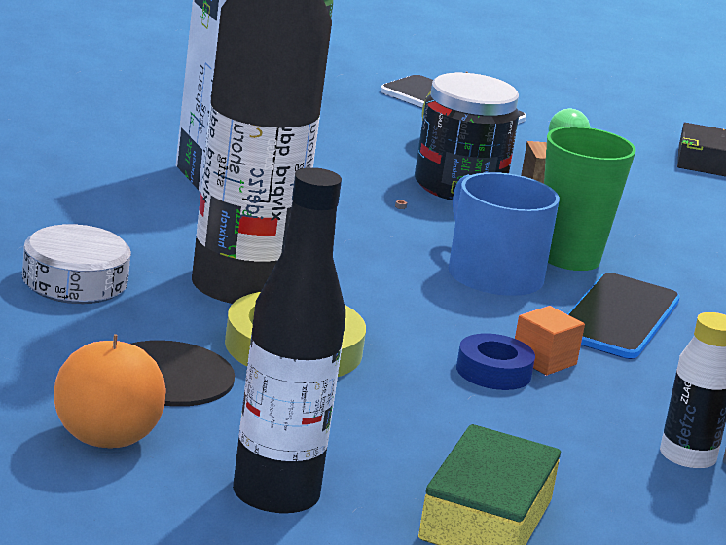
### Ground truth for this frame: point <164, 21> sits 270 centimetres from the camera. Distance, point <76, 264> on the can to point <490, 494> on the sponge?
About 51 centimetres

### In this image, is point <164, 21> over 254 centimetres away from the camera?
Yep

